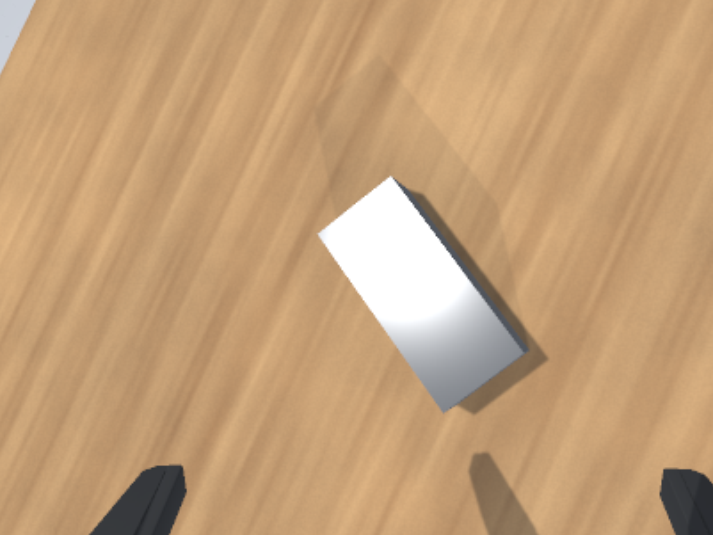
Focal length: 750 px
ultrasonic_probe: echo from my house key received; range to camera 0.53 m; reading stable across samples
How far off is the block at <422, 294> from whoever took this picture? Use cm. About 20.7 cm.
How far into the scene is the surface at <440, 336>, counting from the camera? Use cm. Roughly 20.4 cm.
